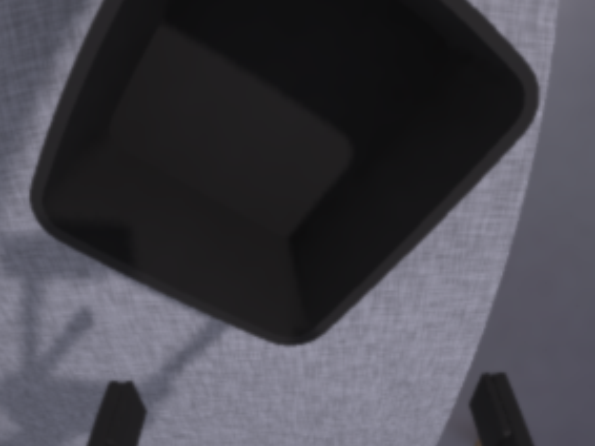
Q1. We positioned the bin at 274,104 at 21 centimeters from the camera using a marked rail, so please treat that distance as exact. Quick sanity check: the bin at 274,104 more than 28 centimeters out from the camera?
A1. no

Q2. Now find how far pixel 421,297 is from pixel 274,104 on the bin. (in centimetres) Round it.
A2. 17 centimeters

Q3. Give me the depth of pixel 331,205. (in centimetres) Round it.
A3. 24 centimeters

